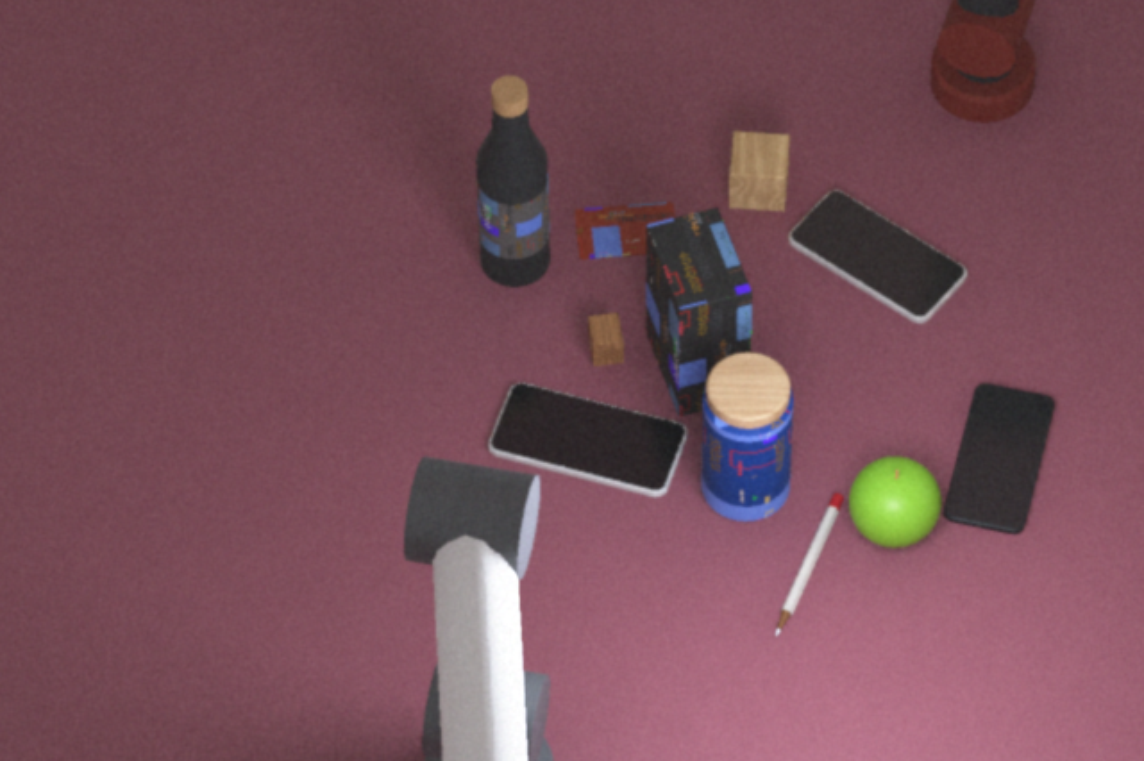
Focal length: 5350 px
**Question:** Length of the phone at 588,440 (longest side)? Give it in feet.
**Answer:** 0.5 feet

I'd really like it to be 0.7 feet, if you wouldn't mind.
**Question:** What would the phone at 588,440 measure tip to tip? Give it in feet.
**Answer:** 0.5 feet

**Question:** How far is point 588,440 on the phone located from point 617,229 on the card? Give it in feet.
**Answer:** 0.7 feet

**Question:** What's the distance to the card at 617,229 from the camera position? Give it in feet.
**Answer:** 15.1 feet

